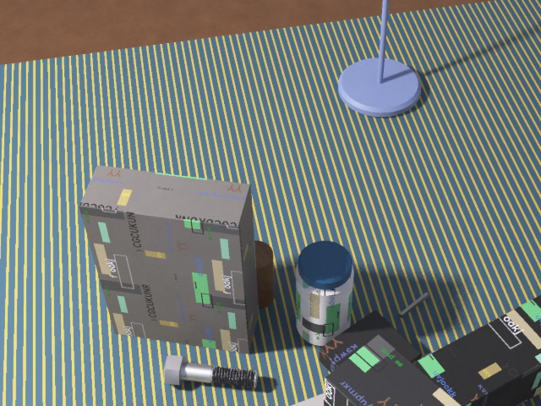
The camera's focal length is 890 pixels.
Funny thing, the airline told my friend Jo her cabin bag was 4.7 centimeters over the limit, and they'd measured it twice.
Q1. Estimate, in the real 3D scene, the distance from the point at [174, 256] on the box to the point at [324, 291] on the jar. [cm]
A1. about 16.3 centimeters

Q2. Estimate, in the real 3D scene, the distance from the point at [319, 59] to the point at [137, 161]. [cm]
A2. about 33.6 centimeters

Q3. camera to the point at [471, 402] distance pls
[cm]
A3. about 88.2 centimeters

